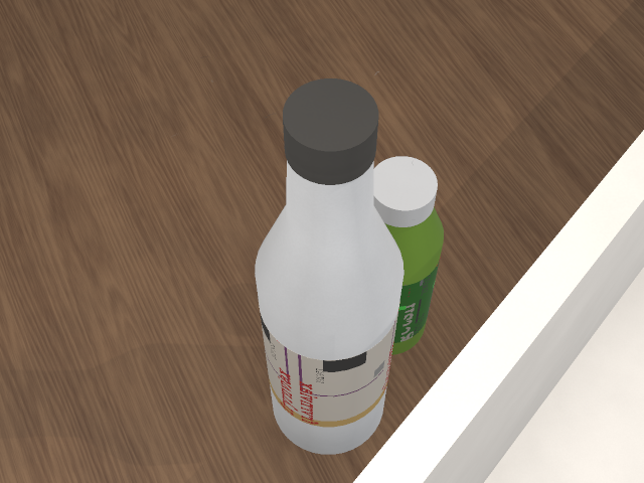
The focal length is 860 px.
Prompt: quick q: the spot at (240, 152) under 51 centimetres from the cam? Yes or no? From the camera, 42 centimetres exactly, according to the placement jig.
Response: Yes.

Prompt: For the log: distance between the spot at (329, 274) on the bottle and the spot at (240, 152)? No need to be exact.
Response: I get 20 centimetres.

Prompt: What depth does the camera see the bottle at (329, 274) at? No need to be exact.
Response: The depth is 24 centimetres.

